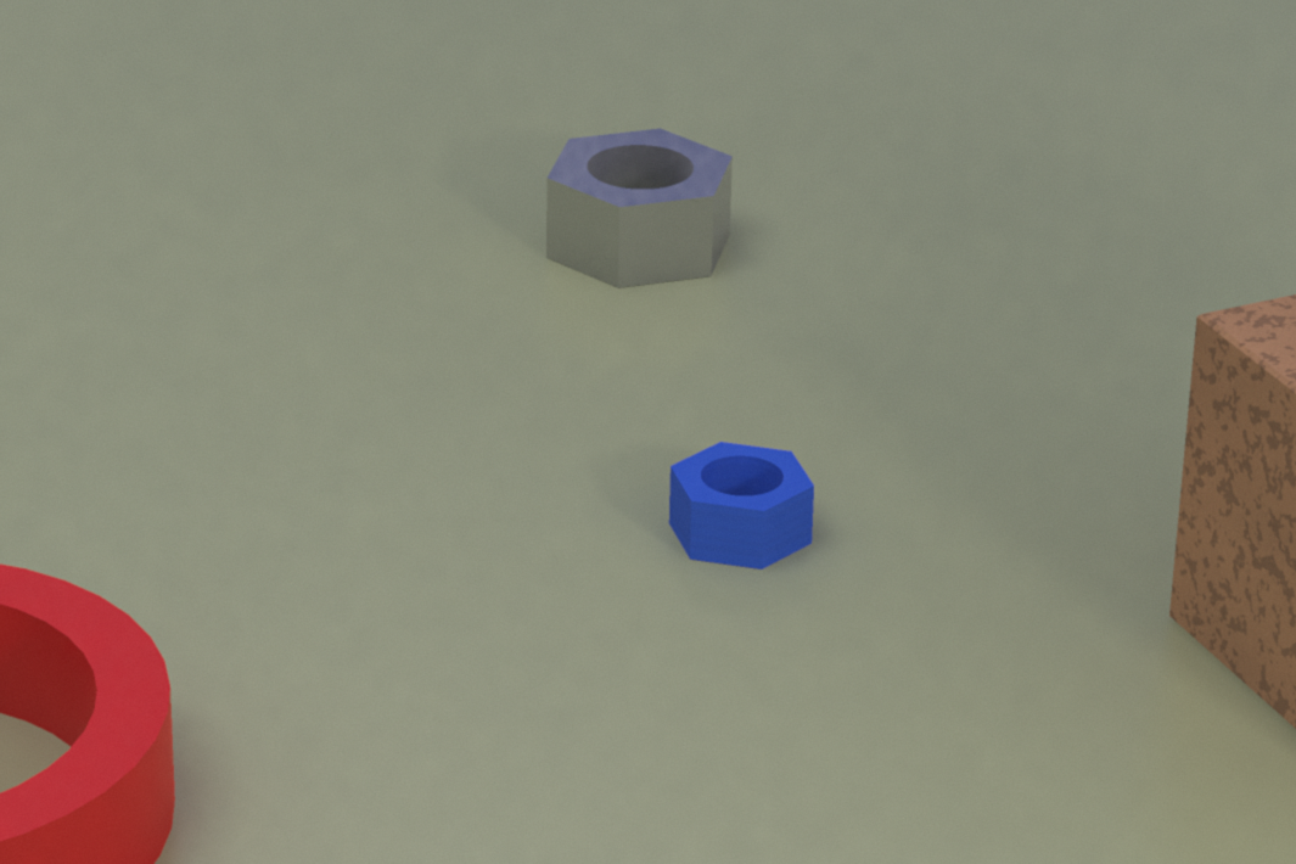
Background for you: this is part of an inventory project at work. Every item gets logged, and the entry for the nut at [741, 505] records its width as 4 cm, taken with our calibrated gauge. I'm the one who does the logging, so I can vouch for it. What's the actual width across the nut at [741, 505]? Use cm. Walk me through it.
True span ≈ 4.0 cm (given)
So the width is 4.0 cm.
